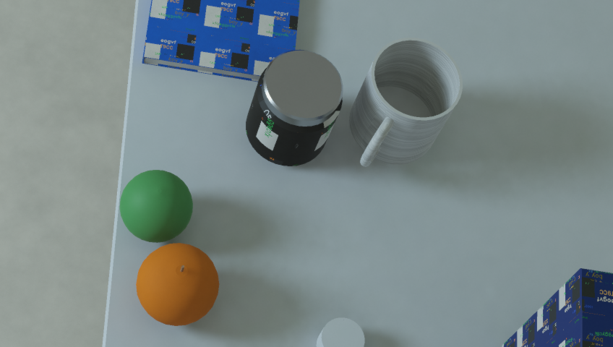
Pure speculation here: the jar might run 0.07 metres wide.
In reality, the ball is 0.07 metres wide.
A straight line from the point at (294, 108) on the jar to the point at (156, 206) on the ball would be 0.15 metres long.
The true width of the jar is 0.08 metres.
